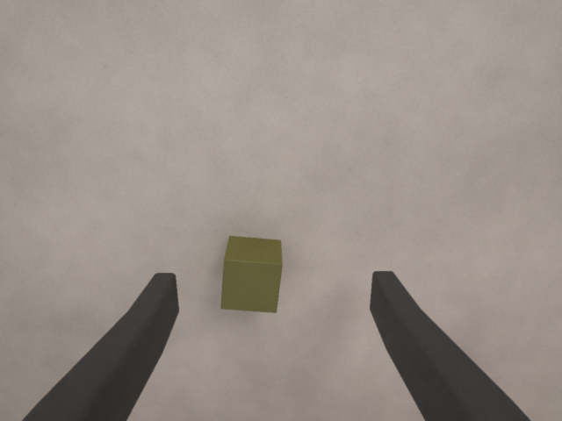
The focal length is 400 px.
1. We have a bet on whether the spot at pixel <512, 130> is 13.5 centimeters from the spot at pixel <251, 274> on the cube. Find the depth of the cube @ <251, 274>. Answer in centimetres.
15.6
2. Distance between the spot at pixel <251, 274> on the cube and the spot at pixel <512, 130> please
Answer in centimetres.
11.9
